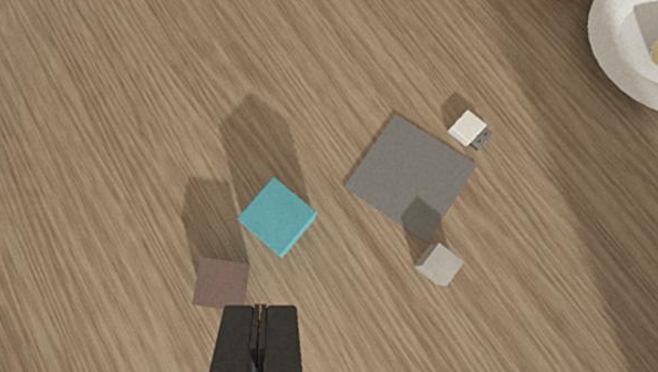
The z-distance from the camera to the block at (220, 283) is 32.1 centimeters.
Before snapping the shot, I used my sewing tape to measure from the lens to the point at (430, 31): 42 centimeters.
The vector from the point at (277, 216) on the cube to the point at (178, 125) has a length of 14.3 centimeters.
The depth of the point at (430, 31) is 42 centimeters.
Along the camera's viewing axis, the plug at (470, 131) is 38.8 centimeters out.
